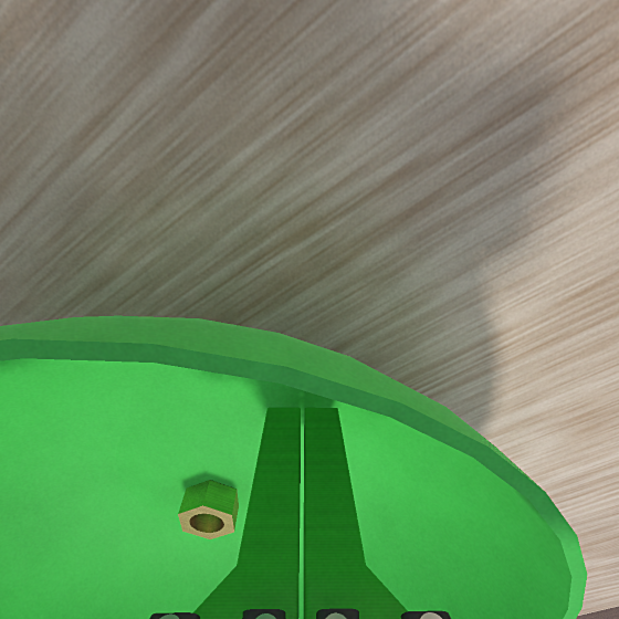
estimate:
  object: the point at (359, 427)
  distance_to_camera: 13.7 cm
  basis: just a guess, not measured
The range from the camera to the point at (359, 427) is 11.4 cm.
